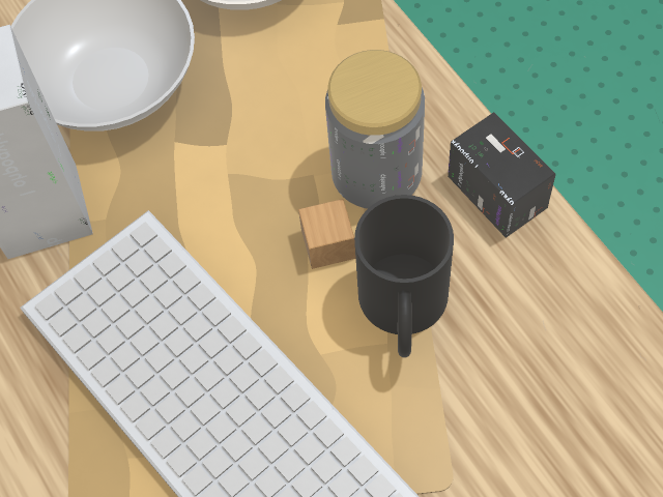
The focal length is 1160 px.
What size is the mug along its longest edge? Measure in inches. 4.7 inches.
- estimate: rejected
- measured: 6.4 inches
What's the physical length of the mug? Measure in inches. 6.4 inches.
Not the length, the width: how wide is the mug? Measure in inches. 3.6 inches.
